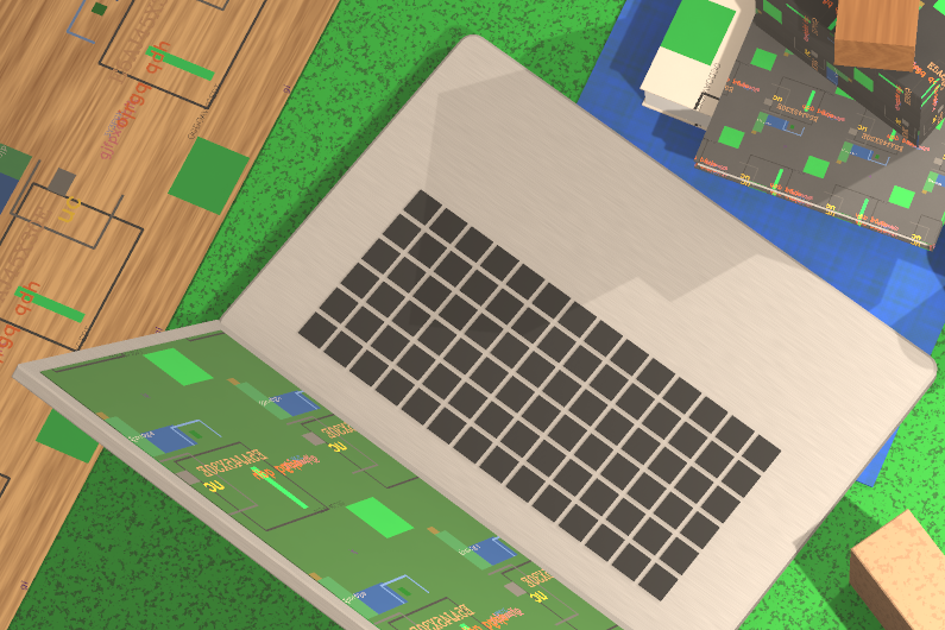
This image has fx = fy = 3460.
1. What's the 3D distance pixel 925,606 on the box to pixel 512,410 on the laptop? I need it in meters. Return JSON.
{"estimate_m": 0.27}
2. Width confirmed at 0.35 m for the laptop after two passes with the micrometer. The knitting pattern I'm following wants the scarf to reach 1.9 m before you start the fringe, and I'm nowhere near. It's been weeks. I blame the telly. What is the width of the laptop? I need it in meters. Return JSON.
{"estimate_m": 0.35}
